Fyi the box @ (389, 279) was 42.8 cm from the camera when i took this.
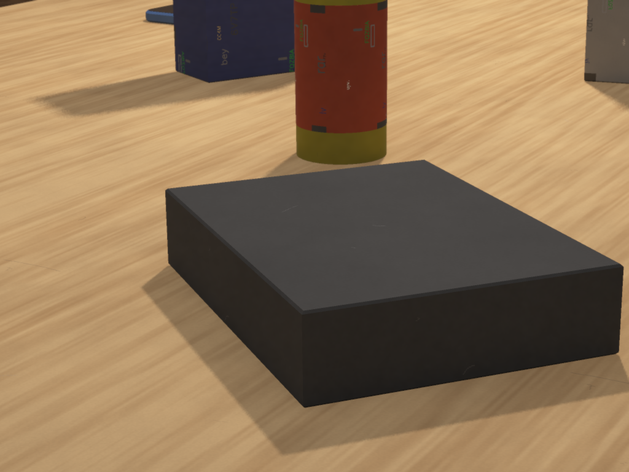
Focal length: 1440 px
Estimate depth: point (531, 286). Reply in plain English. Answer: The camera is separated from point (531, 286) by 42.9 cm.
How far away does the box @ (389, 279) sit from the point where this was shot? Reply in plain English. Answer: The box @ (389, 279) is at a depth of 42.8 cm.
